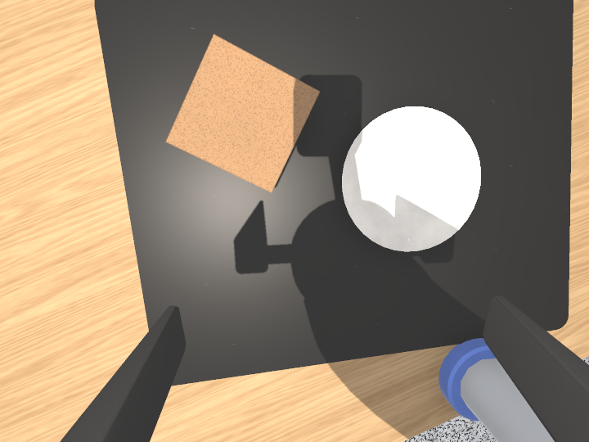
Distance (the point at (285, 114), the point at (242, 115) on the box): 3.6 cm.
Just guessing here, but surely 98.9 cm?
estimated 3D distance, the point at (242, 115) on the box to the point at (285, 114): 3.6 cm.
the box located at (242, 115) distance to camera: 28.3 cm.
